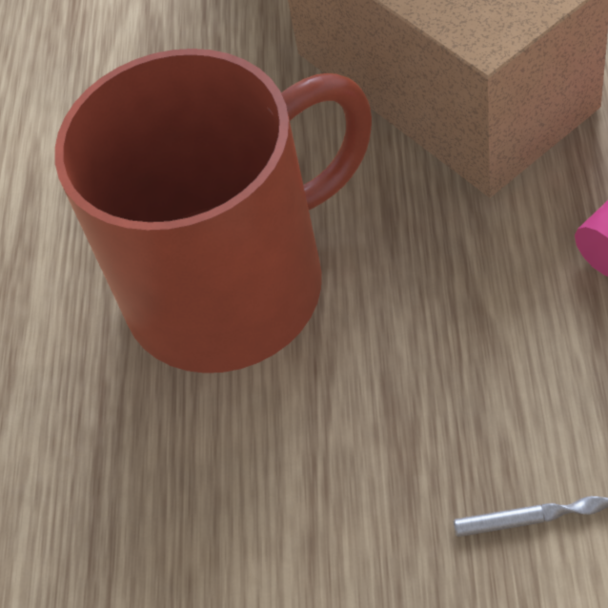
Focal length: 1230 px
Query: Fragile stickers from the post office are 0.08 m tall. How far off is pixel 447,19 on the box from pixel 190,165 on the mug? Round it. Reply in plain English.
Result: Looks like 0.12 m.
